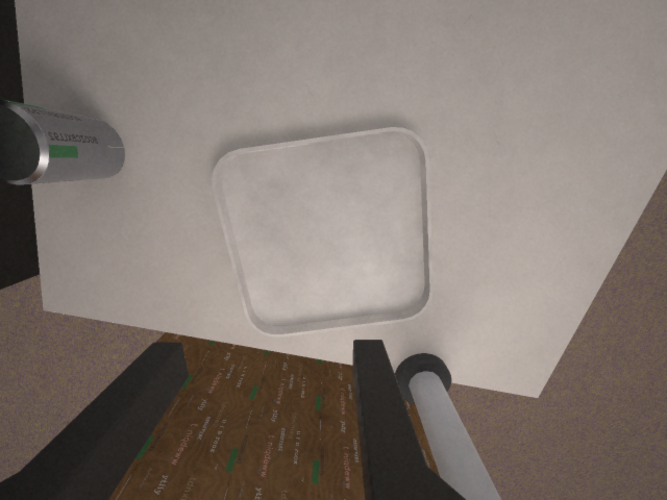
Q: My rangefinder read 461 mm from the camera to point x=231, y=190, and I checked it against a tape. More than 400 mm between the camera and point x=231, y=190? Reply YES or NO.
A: YES
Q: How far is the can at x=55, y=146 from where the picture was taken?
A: 327 mm
